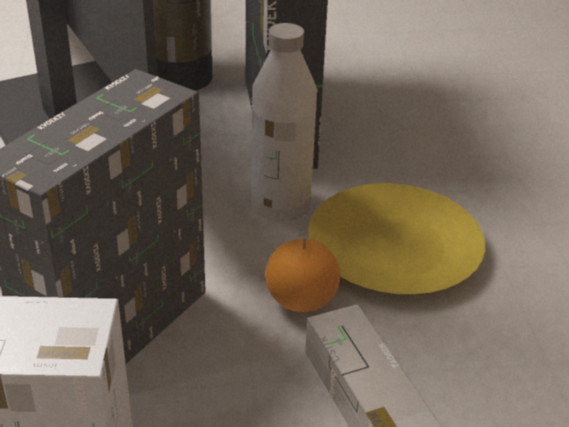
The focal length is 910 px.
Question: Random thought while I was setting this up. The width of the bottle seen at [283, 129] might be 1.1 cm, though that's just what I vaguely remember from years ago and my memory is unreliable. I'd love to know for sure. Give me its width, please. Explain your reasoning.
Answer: Depth ≈ 82.4 cm
Opposite edges: (253, 121), (314, 123)
Apparent size = sqrt((314 - 253)^2 + (123 - 121)^2) = 61 px
Real size = depth * apparent size / focal length = 82.4 * 61 / 910 = 5.5 cm
